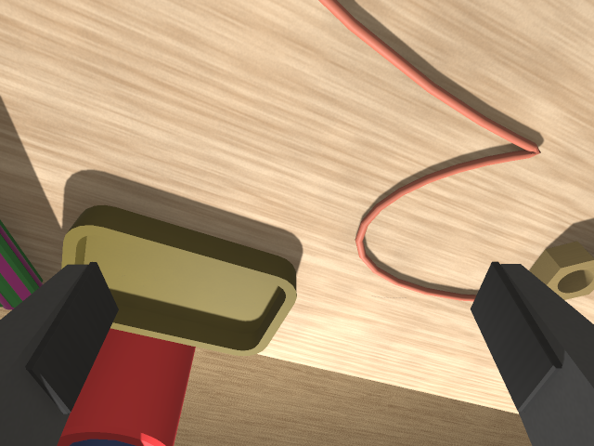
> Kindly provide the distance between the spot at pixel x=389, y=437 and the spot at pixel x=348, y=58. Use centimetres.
201.5
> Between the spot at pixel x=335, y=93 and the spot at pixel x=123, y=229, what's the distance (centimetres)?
10.3
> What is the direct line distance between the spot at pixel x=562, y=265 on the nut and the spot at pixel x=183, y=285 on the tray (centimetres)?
18.5
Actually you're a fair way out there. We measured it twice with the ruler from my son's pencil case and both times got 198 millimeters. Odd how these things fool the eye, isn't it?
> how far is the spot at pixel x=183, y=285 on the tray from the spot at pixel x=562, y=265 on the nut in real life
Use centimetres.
19.8
